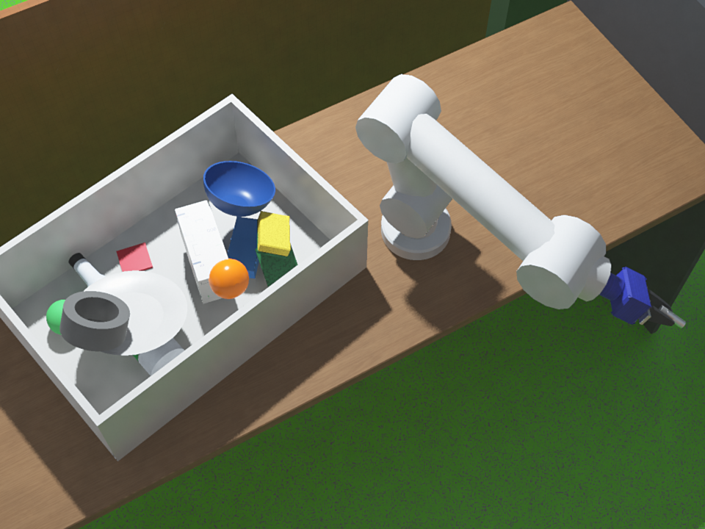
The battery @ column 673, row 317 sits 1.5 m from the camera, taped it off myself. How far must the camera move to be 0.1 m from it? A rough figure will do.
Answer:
1.4 m
